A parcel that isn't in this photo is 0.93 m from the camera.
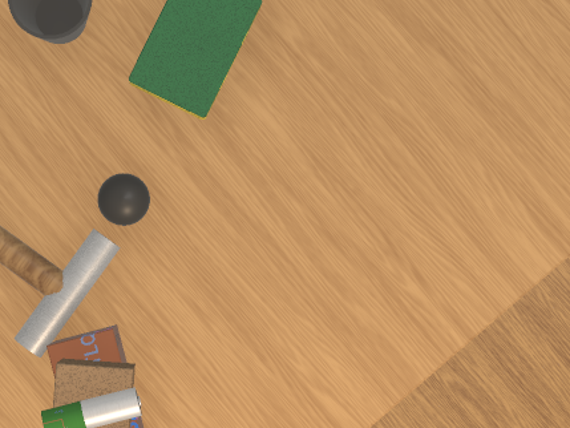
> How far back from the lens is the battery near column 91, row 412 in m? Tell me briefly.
Roughly 1.3 m from the viewpoint.
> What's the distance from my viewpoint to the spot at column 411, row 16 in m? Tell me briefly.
Close to 1.51 m.
